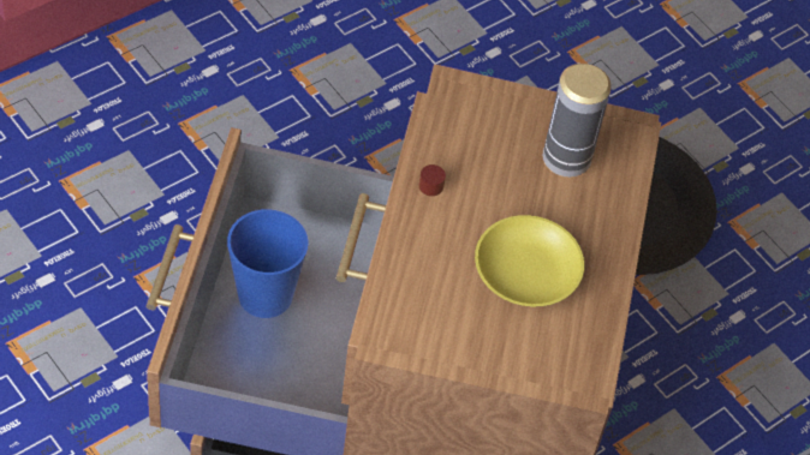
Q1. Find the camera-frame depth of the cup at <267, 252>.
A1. Seen from the camera, the cup at <267, 252> lies at a depth of 2.21m.

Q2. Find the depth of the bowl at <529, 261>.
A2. Along the camera's viewing axis, the bowl at <529, 261> is 1.98m out.

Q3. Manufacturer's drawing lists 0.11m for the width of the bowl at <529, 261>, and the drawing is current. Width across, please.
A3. The width across the bowl at <529, 261> works out to 0.11m.

